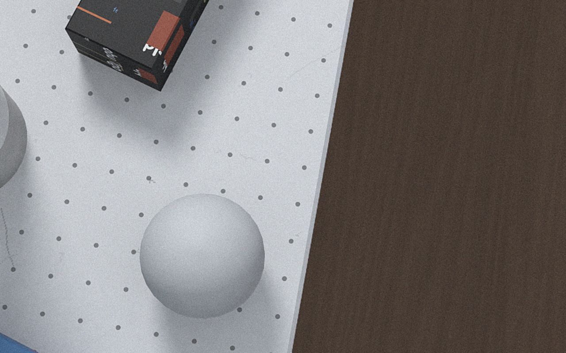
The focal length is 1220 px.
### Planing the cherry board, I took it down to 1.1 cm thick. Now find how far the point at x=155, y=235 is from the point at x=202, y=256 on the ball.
2.5 cm

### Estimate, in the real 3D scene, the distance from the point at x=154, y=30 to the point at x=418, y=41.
99.9 cm

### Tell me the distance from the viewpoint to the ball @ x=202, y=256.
52.5 cm

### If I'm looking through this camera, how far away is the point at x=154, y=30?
56.4 cm

